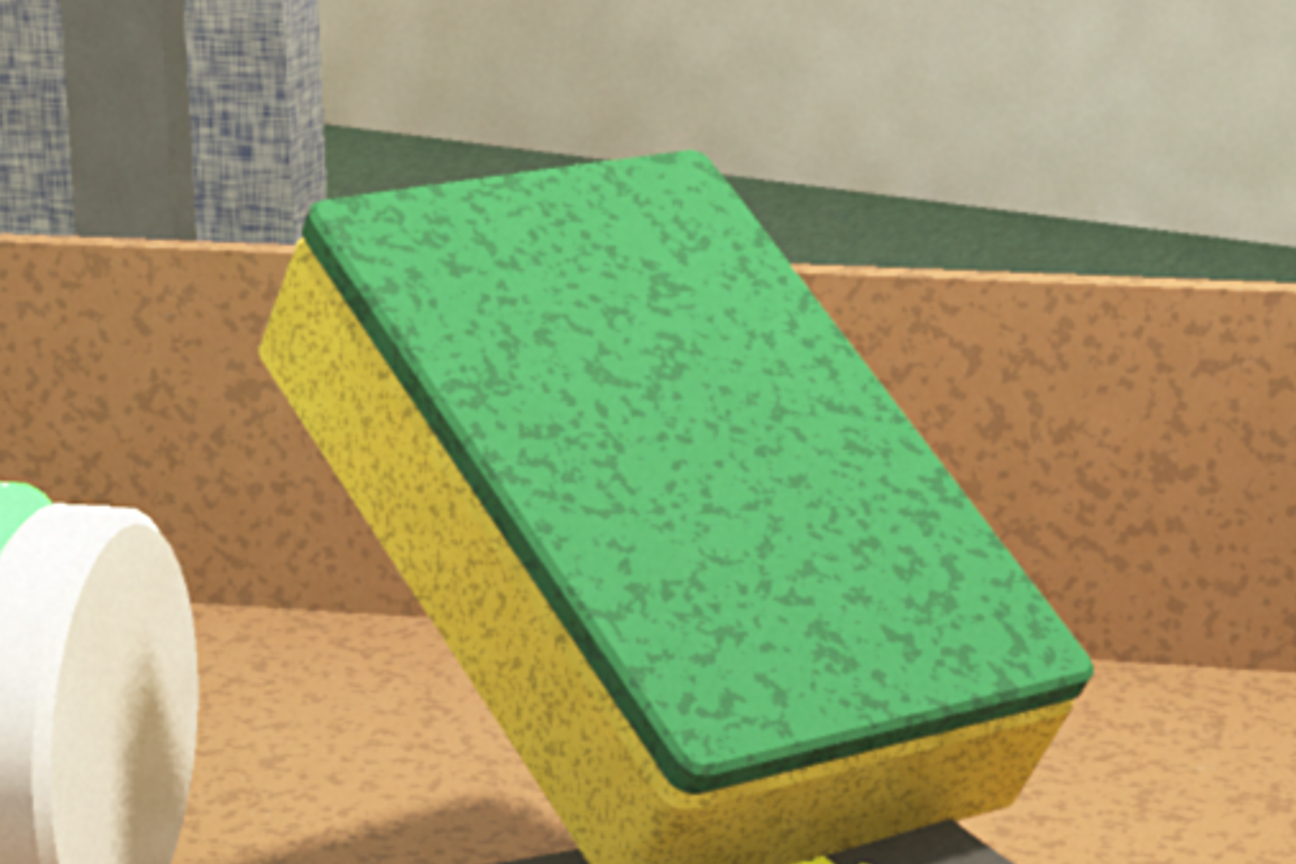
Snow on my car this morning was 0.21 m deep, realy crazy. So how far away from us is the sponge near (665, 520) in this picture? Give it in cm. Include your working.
Physical size ≈ 11.5 cm
Endpoints: (464, 183), (887, 834)
Apparent size = √((887 - 464)² + (834 - 183)²) = 776 px
Focal length ≈ 3810 px
Depth = focal length · physical size / apparent size = 3810 · 11.5 / 776 = 56.5 cm
